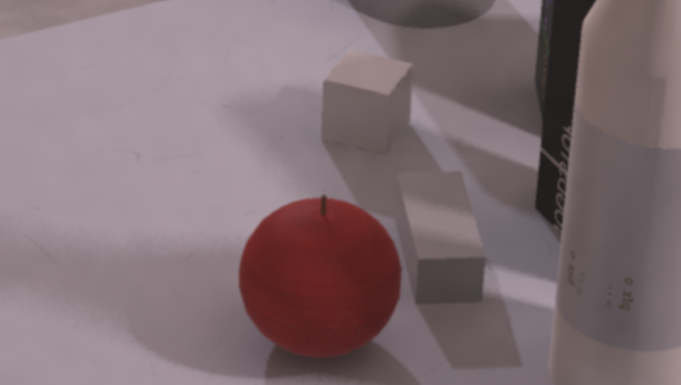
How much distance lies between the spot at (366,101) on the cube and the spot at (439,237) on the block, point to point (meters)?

roughly 0.13 m

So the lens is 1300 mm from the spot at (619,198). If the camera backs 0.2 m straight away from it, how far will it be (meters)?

1.5 m

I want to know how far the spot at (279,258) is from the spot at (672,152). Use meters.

roughly 0.19 m

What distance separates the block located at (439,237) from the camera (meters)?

roughly 1.43 m

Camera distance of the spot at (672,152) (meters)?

roughly 1.28 m

